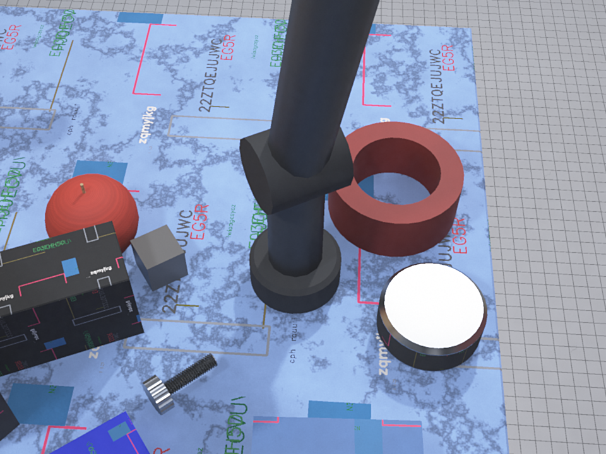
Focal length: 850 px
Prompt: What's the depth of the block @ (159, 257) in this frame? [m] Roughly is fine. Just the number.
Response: 0.69

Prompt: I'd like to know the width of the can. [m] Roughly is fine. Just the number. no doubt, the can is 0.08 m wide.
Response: 0.08

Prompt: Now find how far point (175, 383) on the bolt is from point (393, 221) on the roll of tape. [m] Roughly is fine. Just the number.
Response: 0.21

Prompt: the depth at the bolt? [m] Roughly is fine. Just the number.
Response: 0.62

